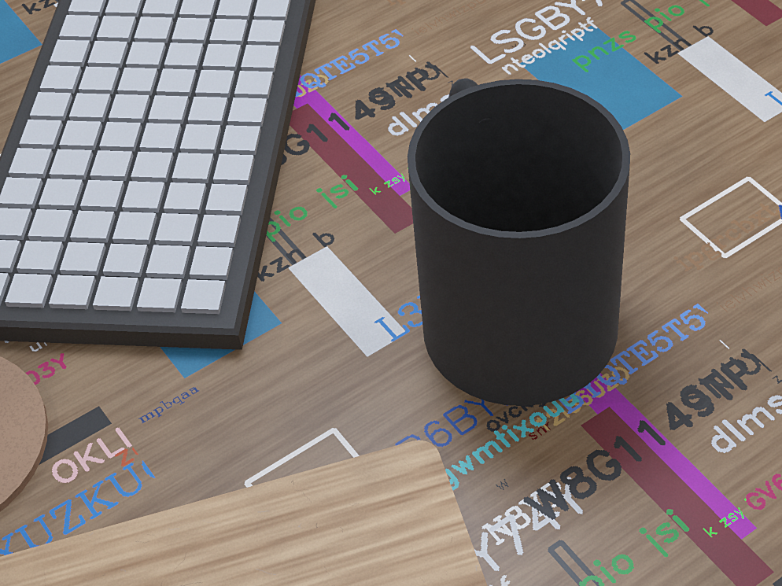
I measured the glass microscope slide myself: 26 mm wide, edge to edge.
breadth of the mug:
81 mm
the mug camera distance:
557 mm
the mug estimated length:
133 mm
